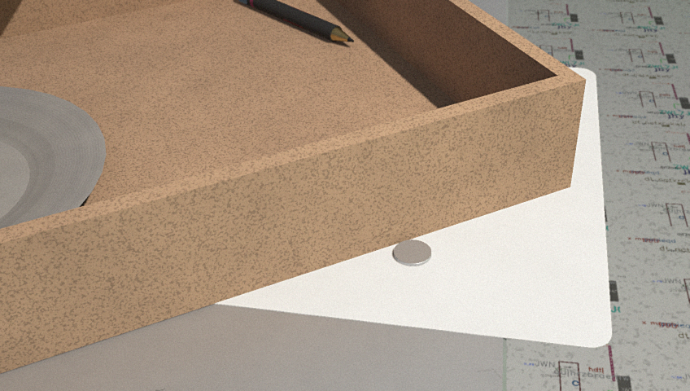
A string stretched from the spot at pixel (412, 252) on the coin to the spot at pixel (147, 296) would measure 14.8 cm.
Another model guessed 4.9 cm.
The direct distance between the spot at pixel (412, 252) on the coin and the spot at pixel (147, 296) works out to 14.8 cm.
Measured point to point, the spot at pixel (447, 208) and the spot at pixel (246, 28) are 30.7 cm apart.
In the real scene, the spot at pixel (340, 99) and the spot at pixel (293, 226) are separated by 19.3 cm, point to point.
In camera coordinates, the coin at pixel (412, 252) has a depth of 49.4 cm.
